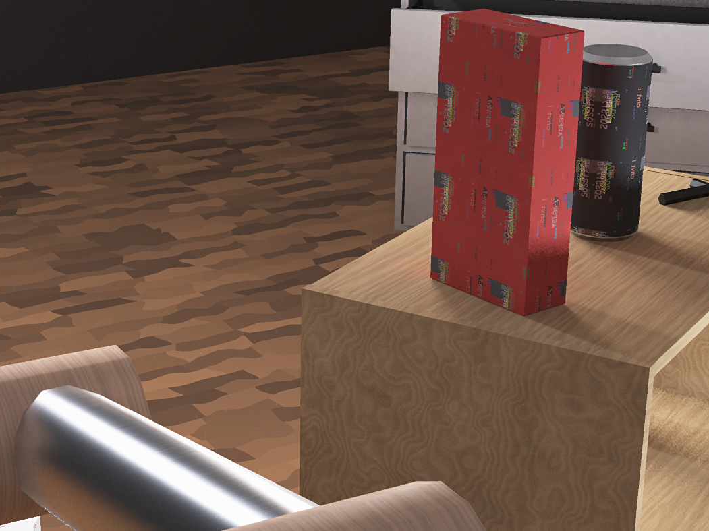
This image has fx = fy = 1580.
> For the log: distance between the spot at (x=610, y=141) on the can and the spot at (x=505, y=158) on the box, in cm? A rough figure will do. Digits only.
16
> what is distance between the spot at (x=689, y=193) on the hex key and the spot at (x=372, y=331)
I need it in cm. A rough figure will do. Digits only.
35
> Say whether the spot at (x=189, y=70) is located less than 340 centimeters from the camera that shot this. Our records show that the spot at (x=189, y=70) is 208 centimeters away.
yes
